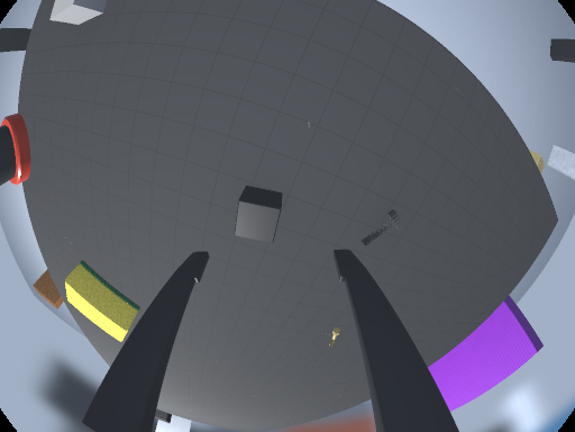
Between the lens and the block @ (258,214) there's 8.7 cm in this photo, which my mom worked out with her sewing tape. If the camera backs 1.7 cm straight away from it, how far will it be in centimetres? That would be 10.4 cm.
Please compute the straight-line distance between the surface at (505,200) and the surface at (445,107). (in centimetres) Measured in 3D, the distance from the surface at (505,200) to the surface at (445,107) is 9.7 cm.
